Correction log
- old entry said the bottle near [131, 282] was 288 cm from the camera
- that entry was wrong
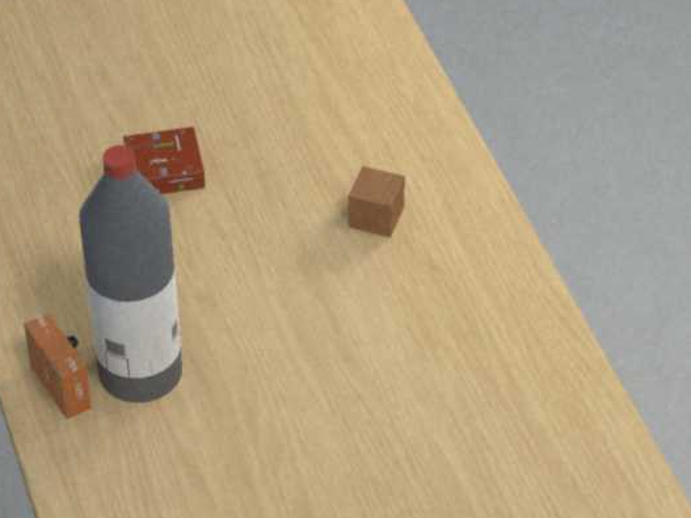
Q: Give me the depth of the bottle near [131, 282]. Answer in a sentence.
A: It's roughly 212 cm from the lens.
